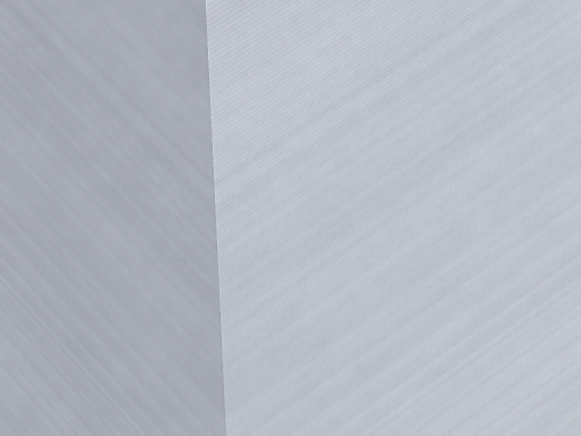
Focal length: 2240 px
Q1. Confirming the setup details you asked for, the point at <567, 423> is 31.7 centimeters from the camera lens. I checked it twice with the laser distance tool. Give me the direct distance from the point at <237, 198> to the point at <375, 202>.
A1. about 2.4 centimeters

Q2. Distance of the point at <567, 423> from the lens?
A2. 31.7 centimeters

